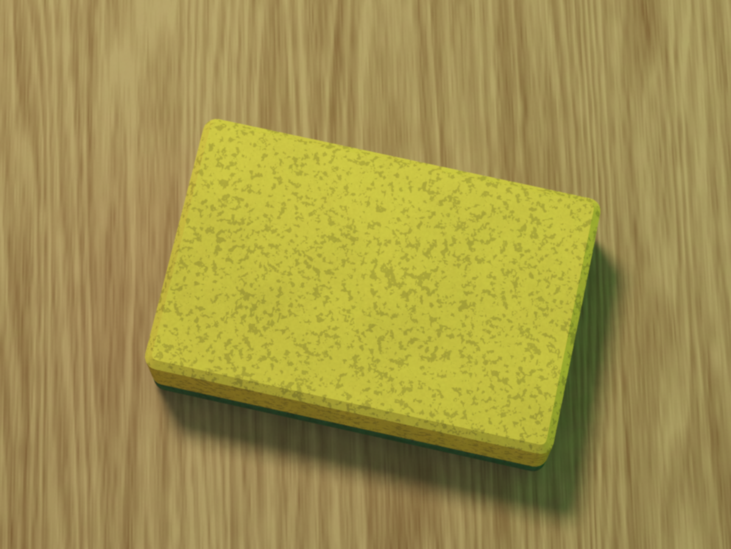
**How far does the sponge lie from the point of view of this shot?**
about 560 millimeters

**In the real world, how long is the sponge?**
about 107 millimeters

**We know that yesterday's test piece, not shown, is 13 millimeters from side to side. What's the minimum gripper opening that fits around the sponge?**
about 73 millimeters

